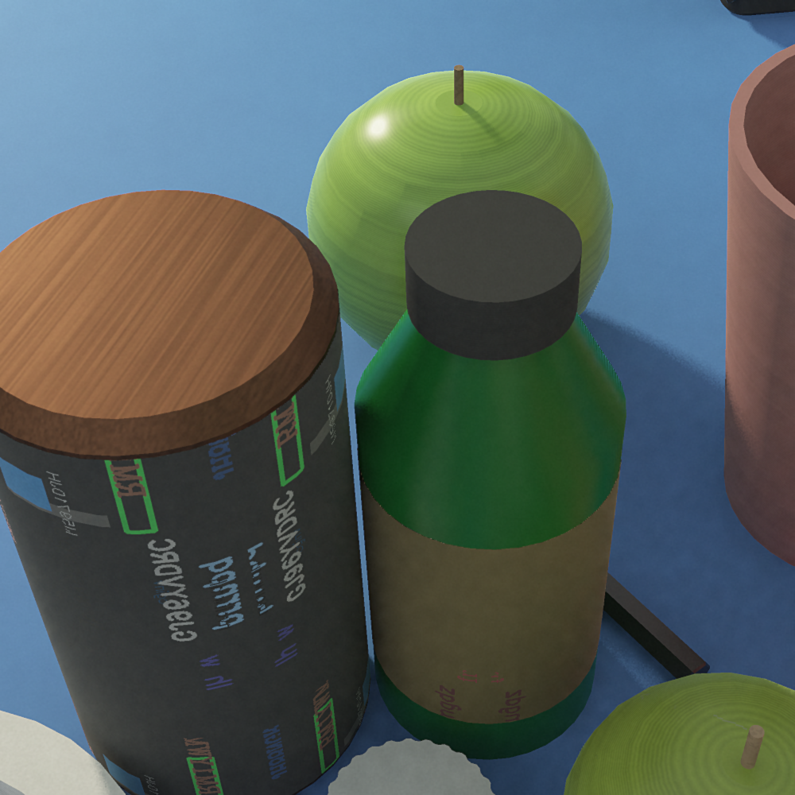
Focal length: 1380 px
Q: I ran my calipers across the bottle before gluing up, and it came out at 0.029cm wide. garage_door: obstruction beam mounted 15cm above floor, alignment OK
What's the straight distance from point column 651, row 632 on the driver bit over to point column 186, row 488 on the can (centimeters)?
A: About 14.1cm.
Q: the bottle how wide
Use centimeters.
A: It looks closer to 4.9cm, so I'd double-check that 0.029cm.
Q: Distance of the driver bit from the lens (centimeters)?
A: The depth is 31.7cm.
